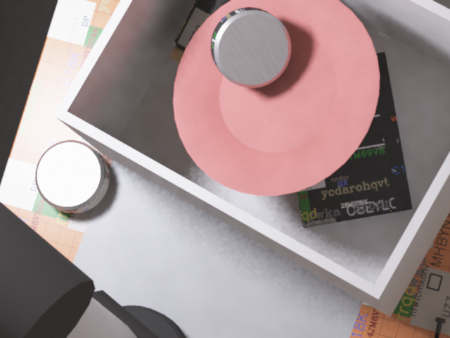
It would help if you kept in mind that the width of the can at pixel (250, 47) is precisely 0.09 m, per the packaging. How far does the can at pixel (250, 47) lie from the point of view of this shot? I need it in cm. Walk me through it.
Actual span ≈ 9.0 cm (given)
Edge pixels: (222, 18), (279, 75)
Span in pixels = √((279 − 222)² + (75 − 18)²) = 81 px
Focal length ≈ 1570 px
Distance = focal length × actual span / span in pixels = 1570 × 9.0 / 81 = 174.4 cm
